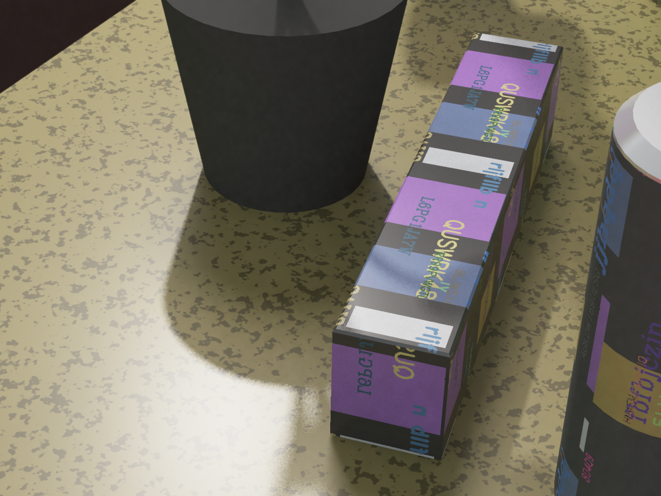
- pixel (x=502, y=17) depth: 65.2 cm
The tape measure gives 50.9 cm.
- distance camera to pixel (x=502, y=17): 50.9 cm
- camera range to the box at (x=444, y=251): 34.1 cm
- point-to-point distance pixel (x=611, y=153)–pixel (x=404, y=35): 24.4 cm
